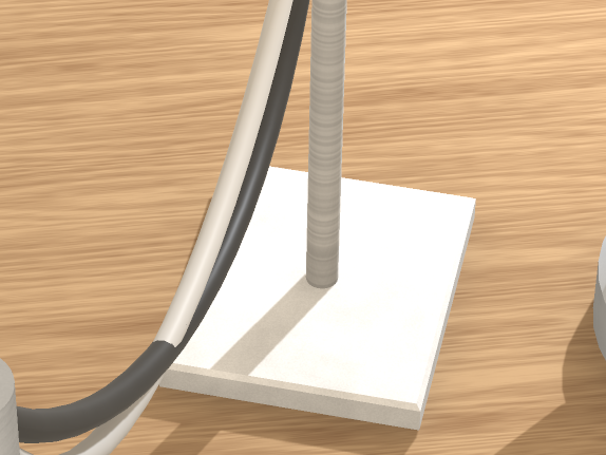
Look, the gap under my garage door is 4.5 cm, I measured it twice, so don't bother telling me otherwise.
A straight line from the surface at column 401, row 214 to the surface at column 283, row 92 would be 23.2 cm long.
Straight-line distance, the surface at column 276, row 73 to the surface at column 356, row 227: 22.3 cm.
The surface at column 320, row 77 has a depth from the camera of 119.6 cm.
